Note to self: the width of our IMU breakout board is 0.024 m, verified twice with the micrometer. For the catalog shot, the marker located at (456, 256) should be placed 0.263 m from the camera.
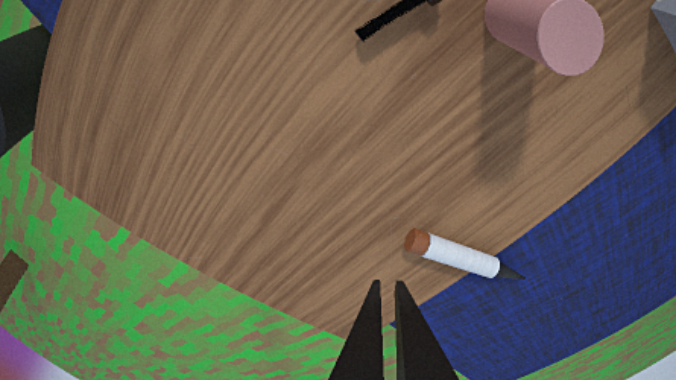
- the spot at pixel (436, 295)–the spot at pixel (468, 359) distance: 0.149 m.
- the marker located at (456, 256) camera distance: 0.219 m.
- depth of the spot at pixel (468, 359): 0.343 m.
